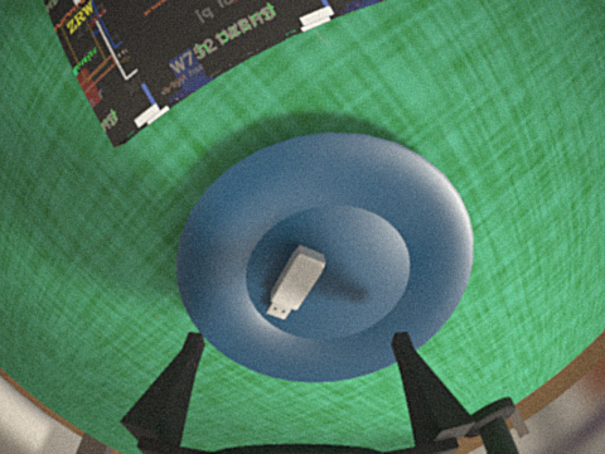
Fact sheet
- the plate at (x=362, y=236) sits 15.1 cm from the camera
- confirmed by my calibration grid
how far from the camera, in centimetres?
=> 15.1 cm.
